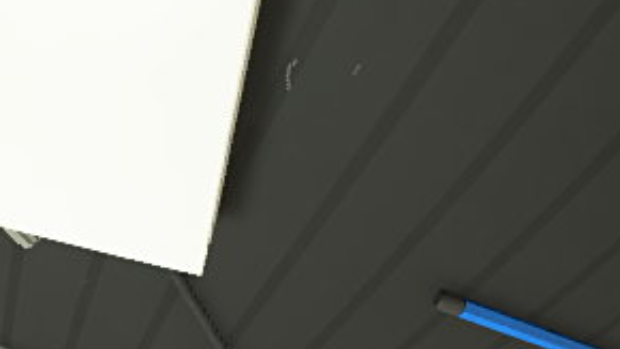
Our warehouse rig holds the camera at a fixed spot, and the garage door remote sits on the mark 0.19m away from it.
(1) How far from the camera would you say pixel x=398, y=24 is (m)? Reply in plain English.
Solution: 0.207m.
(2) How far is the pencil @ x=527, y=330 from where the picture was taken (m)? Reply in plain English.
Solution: 0.298m, roughly.
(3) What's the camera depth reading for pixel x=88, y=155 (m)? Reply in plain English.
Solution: The depth is 0.215m.
